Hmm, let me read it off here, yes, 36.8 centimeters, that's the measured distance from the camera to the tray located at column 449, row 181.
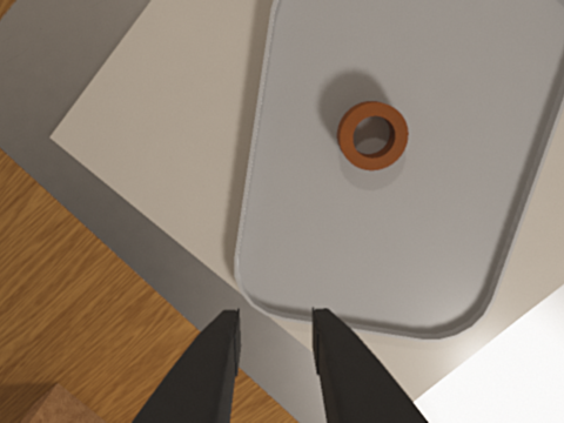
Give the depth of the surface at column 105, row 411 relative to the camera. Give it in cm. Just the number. 151.8
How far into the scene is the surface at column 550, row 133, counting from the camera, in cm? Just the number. 34.8
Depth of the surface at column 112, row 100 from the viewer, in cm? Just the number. 34.9
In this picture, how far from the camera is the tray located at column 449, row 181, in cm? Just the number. 36.8
